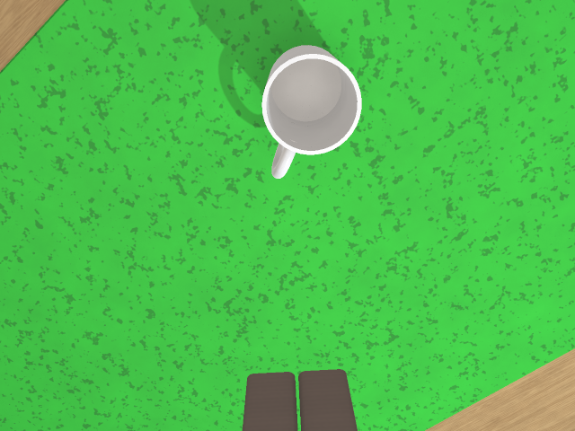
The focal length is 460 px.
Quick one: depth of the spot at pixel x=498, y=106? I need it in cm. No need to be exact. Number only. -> 42
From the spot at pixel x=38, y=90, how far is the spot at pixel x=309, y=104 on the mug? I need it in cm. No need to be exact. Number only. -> 25
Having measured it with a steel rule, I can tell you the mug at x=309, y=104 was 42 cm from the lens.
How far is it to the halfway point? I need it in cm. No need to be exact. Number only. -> 21
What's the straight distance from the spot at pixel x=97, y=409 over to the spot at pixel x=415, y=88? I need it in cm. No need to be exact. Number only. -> 53
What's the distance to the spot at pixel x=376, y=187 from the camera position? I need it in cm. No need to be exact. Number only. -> 46
